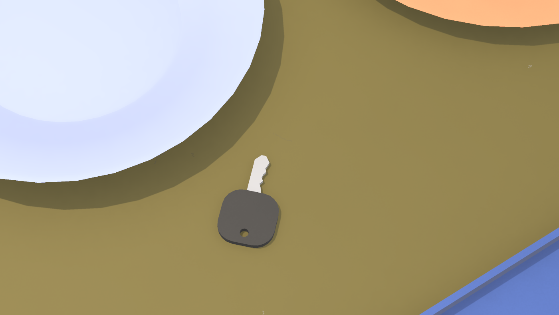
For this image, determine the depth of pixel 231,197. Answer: approx. 442 millimeters
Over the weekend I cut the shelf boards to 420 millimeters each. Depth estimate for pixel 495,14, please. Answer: approx. 477 millimeters
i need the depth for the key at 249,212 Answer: approx. 439 millimeters
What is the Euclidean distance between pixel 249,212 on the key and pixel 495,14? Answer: approx. 156 millimeters
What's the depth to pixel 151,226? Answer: approx. 438 millimeters
